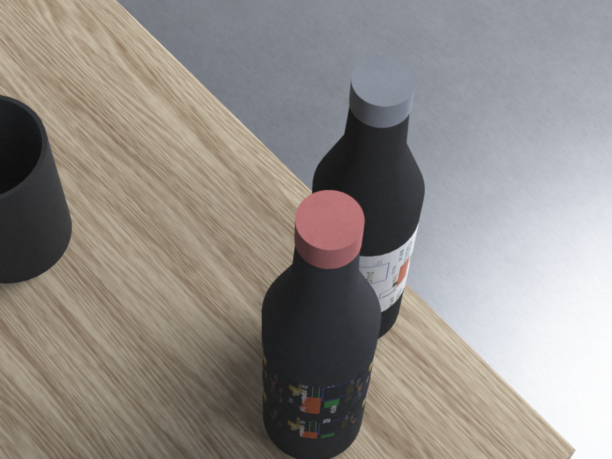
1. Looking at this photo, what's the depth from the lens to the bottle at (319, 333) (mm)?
553 mm
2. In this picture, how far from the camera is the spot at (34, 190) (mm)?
675 mm
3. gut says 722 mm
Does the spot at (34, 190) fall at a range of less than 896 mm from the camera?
yes
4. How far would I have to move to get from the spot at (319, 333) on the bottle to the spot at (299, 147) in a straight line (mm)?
1126 mm
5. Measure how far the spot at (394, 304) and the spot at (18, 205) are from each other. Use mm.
229 mm
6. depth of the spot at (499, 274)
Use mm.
1573 mm
